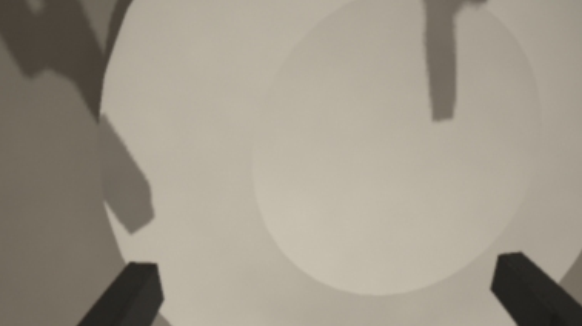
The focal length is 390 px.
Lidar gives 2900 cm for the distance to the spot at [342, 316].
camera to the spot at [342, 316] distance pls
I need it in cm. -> 2900 cm can't be right. It looks like about 15.4 cm.
